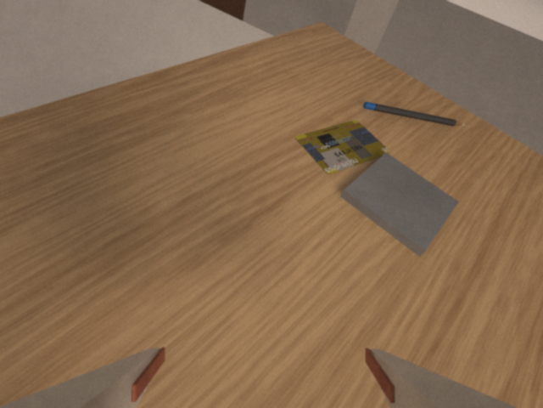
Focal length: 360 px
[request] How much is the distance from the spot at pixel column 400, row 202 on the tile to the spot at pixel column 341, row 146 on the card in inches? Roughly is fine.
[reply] 3
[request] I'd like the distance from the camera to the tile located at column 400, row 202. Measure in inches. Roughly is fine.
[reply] 12
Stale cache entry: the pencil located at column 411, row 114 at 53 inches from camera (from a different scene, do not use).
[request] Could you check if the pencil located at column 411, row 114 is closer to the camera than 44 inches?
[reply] Yes
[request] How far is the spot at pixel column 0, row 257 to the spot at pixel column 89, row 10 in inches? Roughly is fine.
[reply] 13
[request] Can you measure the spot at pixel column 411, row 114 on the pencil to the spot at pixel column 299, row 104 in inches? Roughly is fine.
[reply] 5
